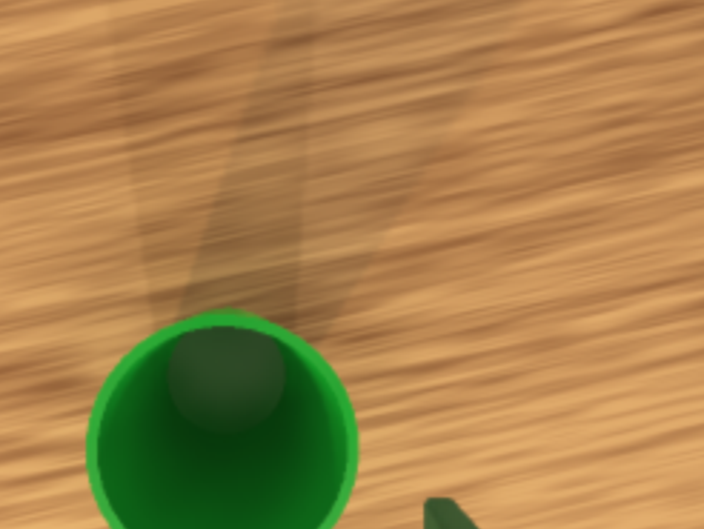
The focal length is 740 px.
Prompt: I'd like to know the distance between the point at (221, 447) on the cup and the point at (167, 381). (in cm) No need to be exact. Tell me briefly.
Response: Looks like 3 centimeters.

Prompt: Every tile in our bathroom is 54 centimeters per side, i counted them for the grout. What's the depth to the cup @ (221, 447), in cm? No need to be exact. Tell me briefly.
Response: It's 26 centimeters away.

